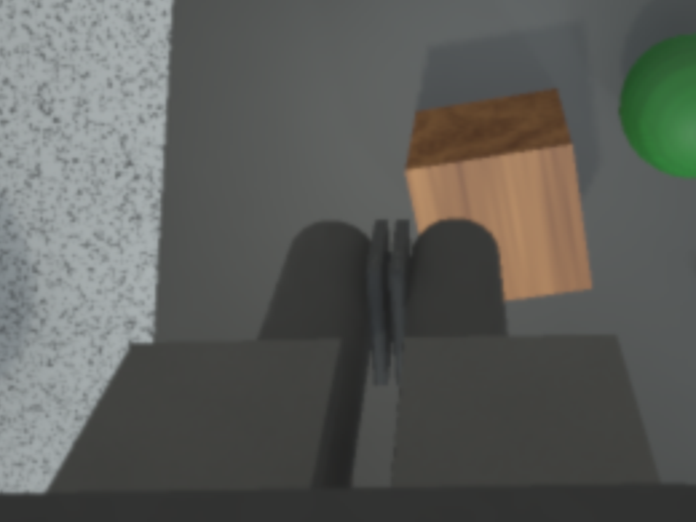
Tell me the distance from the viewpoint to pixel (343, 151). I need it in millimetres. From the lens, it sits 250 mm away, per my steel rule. 250 mm.
